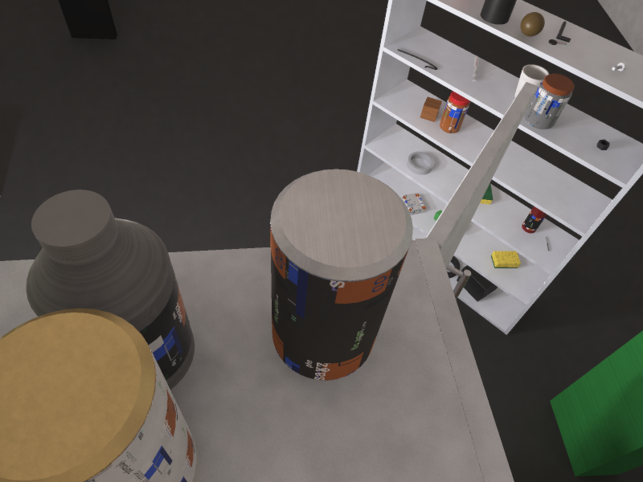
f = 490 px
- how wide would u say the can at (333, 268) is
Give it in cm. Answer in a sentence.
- The span of the can at (333, 268) from edge to edge is 6.2 cm.
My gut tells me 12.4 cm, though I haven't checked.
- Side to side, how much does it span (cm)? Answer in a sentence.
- The can at (333, 268) measures 6.2 cm across.
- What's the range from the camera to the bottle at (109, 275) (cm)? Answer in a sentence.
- Along the camera's viewing axis, the bottle at (109, 275) is 20.9 cm out.
